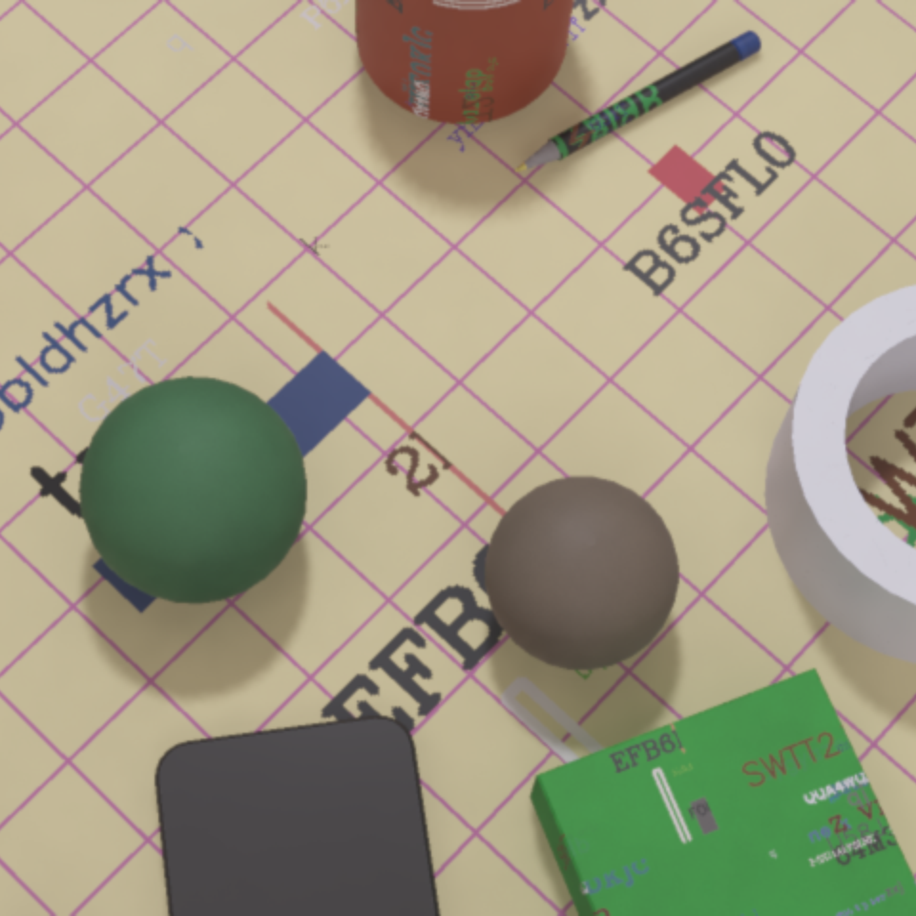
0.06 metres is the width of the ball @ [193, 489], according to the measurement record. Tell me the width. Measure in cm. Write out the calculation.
Real size = 6.0 cm (from the question)
Answer: 6.0 cm
